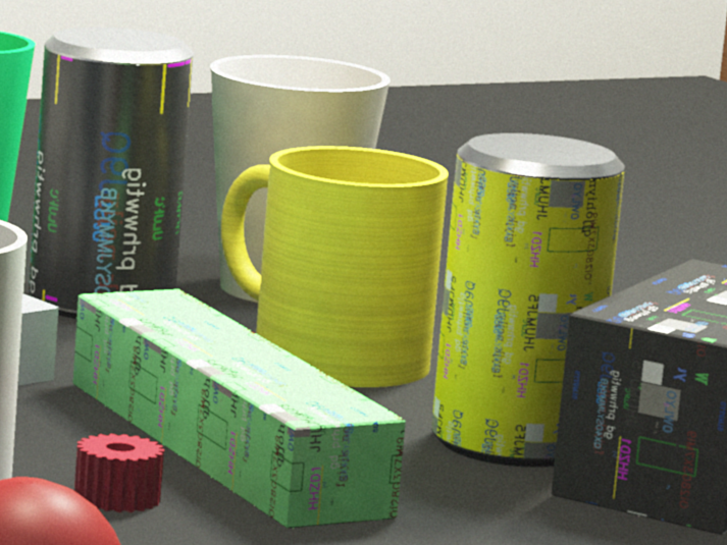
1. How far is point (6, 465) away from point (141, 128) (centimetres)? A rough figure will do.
26 cm
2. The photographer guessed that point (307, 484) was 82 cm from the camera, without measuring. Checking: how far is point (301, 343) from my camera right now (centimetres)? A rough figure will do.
142 cm
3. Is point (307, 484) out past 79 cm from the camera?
yes
